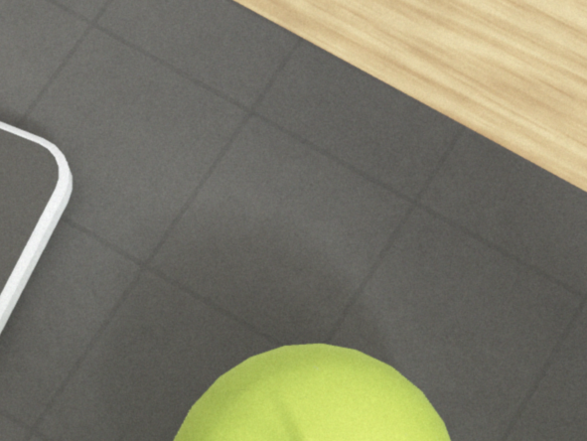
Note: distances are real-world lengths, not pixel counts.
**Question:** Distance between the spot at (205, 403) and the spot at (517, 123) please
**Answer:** That's roughly 82.5 cm.

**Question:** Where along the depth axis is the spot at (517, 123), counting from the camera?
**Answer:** I'd estimate 115.8 cm.

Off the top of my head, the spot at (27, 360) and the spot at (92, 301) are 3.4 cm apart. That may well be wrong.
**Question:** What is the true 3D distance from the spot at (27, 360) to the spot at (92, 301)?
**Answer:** Roughly 2 cm in a straight line.

